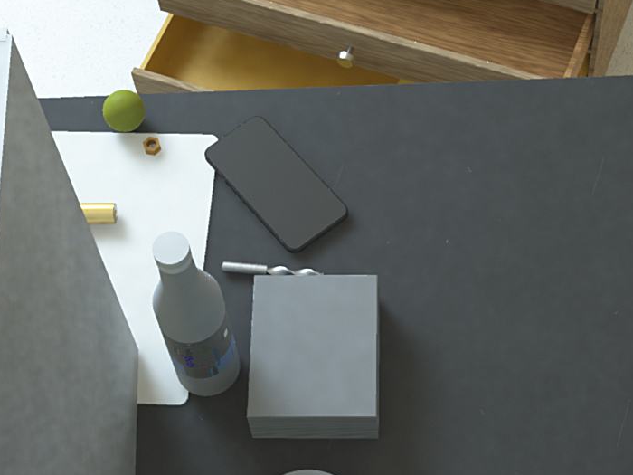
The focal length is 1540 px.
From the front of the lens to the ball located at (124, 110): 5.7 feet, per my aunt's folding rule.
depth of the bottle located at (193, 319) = 4.8 feet
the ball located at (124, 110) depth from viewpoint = 5.7 feet
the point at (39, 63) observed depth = 9.8 feet
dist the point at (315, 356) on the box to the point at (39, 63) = 5.3 feet
